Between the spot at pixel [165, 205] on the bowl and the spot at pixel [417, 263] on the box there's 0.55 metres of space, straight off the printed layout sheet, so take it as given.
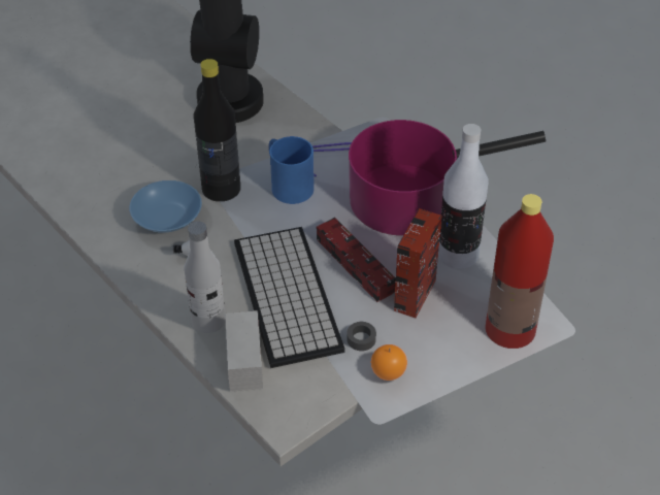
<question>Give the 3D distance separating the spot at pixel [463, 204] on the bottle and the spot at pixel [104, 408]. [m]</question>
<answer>1.27 metres</answer>
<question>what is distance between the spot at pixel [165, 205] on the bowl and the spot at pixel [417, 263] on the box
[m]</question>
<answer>0.55 metres</answer>
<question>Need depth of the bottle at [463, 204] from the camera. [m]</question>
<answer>2.02 metres</answer>
